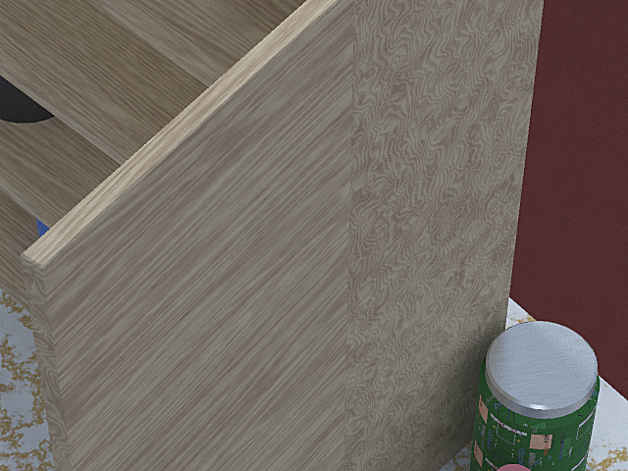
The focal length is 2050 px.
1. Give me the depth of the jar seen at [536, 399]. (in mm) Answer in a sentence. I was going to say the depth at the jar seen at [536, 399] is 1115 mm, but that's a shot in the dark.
Seen from the camera, the jar seen at [536, 399] lies at a depth of 1451 mm.
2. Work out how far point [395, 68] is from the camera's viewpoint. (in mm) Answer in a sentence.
In camera coordinates, point [395, 68] has a depth of 1185 mm.
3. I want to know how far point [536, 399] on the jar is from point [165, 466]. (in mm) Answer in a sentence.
Taking depth into account, point [536, 399] on the jar and point [165, 466] are 362 mm apart.
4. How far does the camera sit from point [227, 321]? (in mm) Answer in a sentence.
The camera sees point [227, 321] at a depth of 1159 mm.
